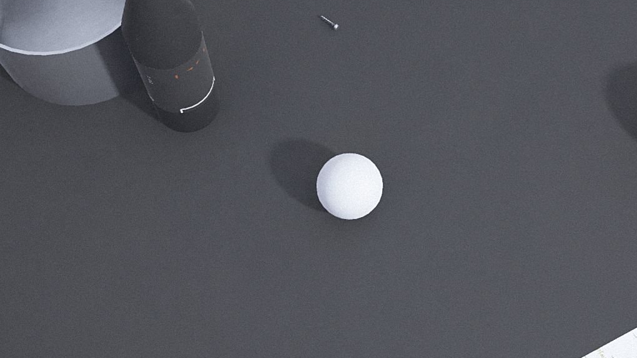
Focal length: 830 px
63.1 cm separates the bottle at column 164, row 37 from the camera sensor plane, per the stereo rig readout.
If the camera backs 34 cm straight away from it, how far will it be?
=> 97.1 cm
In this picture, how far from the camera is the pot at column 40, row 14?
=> 81.7 cm
